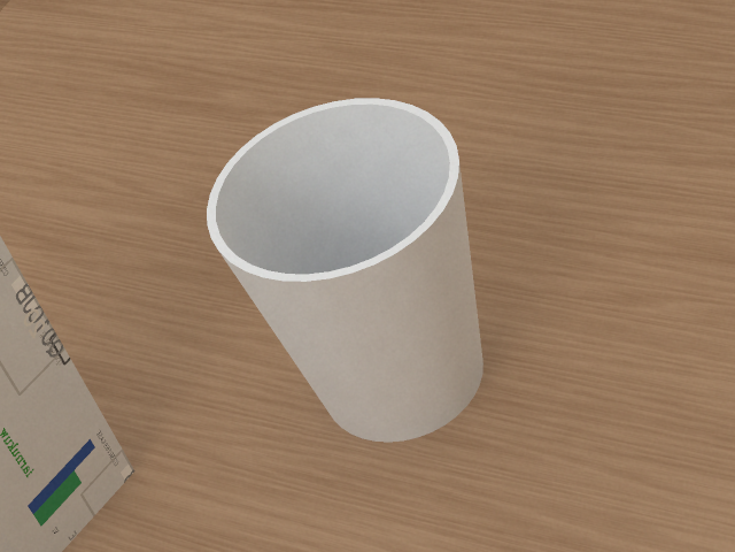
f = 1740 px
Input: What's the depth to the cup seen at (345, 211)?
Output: Approx. 24 in.
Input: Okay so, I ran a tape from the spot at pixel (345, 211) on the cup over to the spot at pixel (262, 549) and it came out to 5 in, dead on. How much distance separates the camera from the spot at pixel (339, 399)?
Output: Approx. 25 in.
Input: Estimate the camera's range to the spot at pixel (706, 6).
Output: Approx. 30 in.
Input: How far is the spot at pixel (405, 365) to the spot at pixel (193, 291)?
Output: Approx. 6 in.
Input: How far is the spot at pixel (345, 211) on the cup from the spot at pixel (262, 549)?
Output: 5 in.
